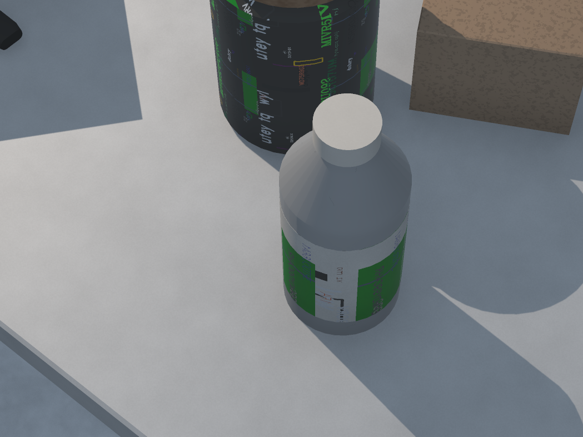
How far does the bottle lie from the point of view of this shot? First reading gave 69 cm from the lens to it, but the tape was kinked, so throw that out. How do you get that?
Real size ≈ 5.9 cm
Opposite edges: (280, 214), (408, 214)
Apparent size = 408 - 280 = 128 px
Focal length ≈ 1310 px
Depth = focal length × real size / apparent size = 1310 × 5.9 / 128 = 60.4 cm
